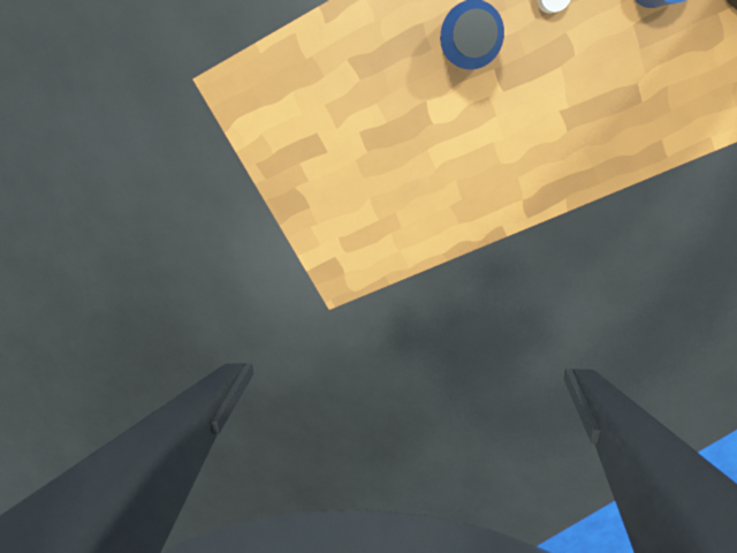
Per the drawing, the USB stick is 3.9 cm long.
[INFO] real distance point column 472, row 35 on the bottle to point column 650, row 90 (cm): 21
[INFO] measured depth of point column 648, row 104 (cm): 44.5
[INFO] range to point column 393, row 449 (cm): 64.9
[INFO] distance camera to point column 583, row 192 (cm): 48.5
